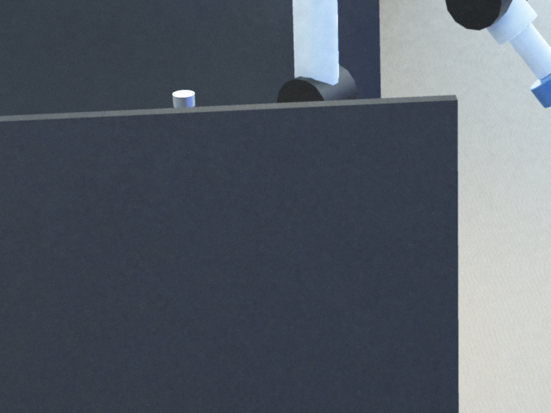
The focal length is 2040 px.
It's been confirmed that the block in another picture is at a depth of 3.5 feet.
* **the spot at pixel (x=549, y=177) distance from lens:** 17.2 feet
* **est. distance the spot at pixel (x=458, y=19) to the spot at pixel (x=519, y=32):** 0.3 feet
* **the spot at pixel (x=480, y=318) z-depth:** 14.5 feet
